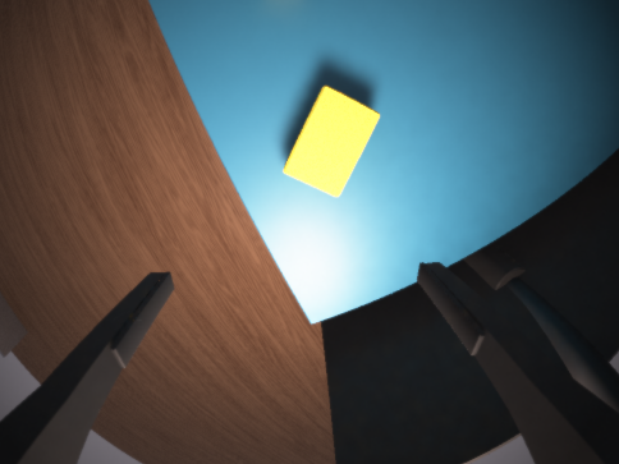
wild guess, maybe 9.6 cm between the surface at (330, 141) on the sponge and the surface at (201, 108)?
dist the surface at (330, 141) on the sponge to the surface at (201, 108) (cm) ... 15
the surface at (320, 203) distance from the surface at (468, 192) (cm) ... 20.3
